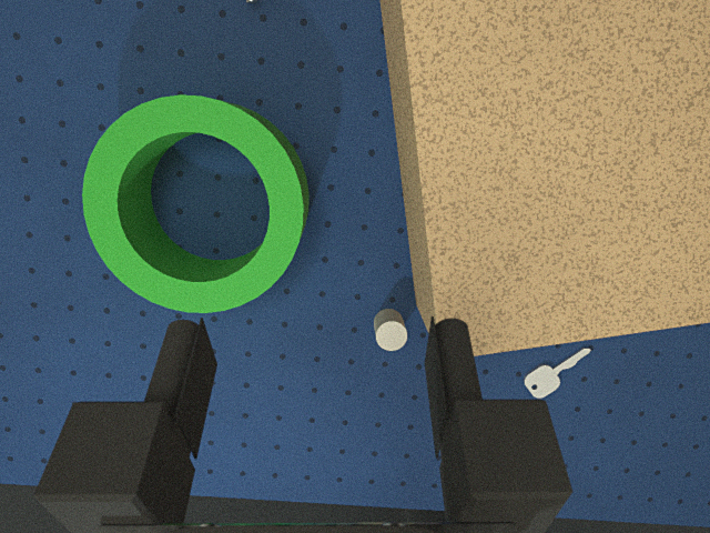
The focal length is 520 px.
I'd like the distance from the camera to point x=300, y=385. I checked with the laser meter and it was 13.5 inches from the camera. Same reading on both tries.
13.5 inches
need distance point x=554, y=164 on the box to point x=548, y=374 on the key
approximately 6.6 inches
